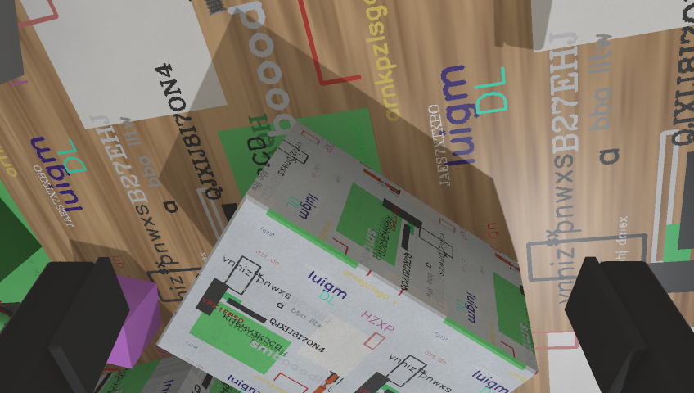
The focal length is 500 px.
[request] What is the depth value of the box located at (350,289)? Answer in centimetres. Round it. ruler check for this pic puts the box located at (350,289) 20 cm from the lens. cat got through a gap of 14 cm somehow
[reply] 20
